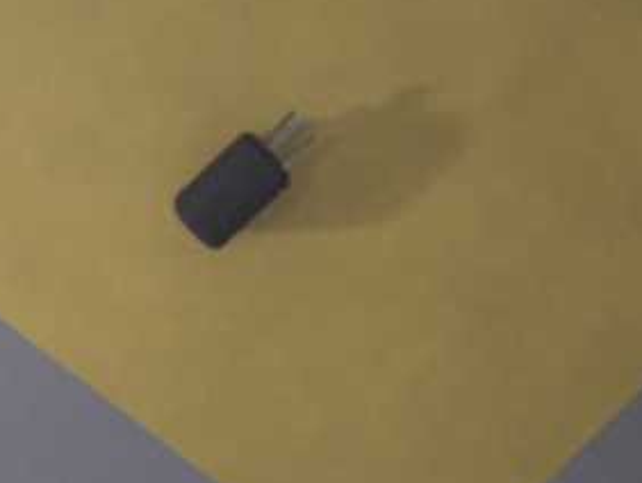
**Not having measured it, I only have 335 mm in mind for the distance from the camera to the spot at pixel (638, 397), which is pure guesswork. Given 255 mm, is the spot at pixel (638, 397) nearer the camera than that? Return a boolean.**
False

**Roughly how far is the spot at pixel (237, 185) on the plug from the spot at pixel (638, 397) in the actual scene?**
210 mm.

